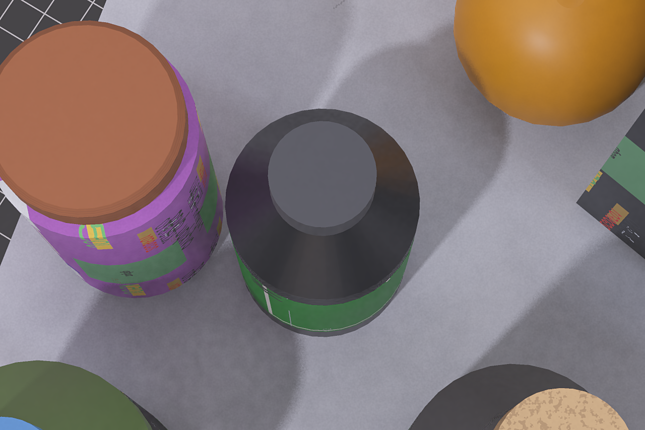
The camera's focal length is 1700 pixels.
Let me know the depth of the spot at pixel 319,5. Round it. 0.61 metres.
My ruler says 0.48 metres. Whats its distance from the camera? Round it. 0.48 metres.
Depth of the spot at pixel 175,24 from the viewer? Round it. 0.48 metres.
